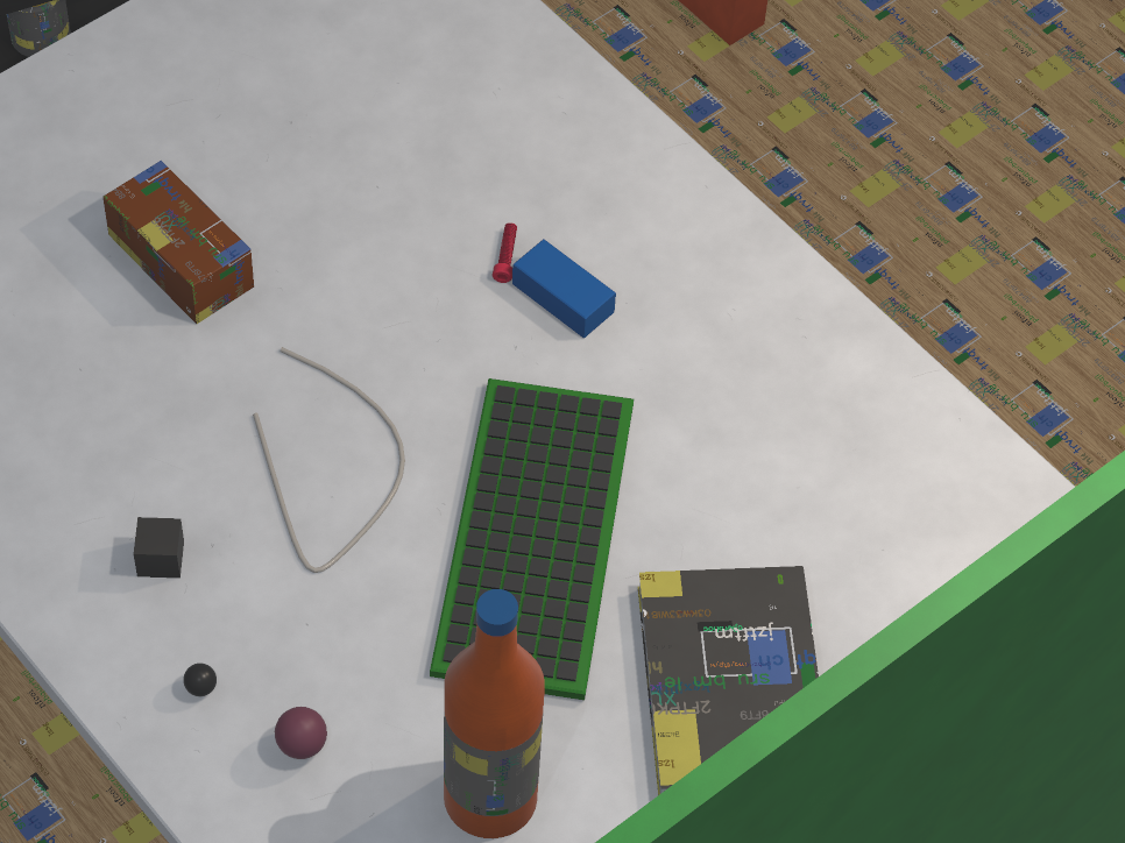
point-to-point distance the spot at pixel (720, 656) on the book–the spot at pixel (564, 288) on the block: 39 cm
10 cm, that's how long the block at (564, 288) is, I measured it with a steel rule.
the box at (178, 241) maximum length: 15 cm
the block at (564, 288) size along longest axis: 10 cm
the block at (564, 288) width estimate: 5 cm
